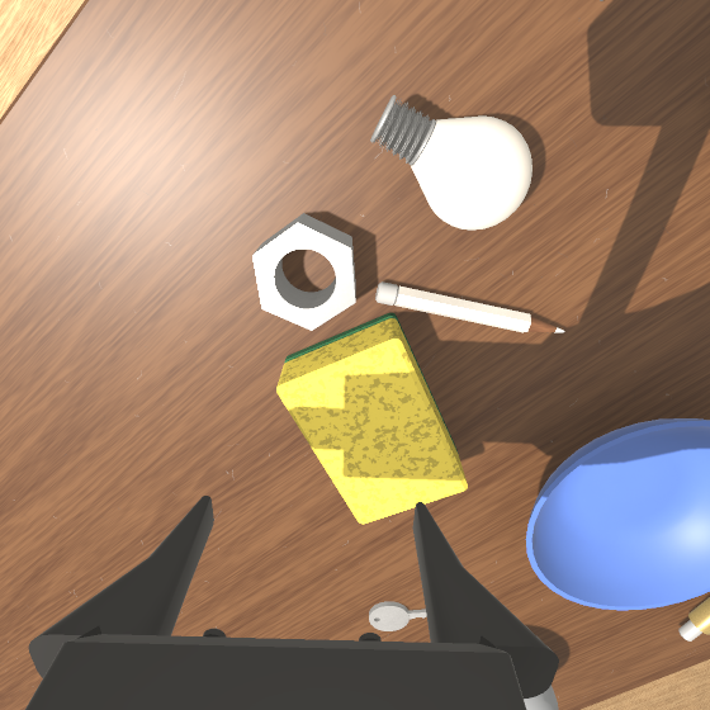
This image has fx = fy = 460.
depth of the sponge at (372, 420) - 7.8 in
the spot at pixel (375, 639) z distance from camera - 3.9 in
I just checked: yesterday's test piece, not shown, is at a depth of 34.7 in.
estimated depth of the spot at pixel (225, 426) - 9.4 in
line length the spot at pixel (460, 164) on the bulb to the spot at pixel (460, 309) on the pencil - 2.6 in
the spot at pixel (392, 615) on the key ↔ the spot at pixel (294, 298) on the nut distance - 9 in
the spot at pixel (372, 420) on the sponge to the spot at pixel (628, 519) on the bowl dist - 6.8 in
